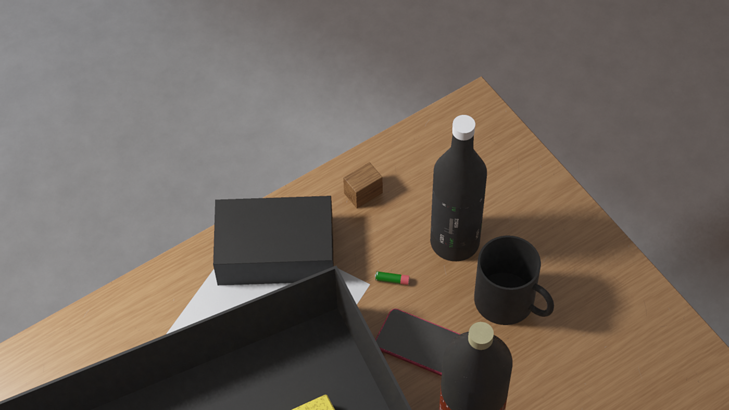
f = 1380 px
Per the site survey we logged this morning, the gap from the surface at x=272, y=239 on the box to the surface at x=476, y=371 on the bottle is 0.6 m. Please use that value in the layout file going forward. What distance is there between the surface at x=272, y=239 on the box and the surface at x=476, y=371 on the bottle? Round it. 0.6 m.
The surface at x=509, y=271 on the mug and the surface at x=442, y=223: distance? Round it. 0.2 m.
